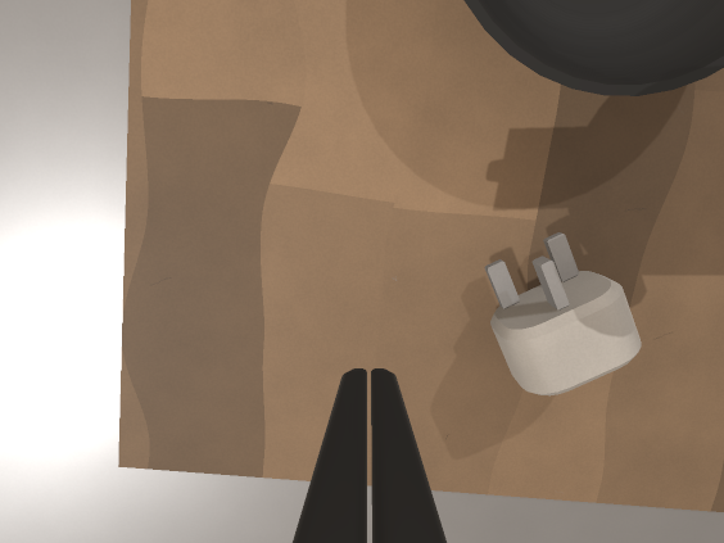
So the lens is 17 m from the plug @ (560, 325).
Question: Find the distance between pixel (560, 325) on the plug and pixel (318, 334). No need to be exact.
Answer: 8 cm

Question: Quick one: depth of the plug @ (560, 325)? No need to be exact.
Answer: 17 m can't be right. It looks like about 17 cm.

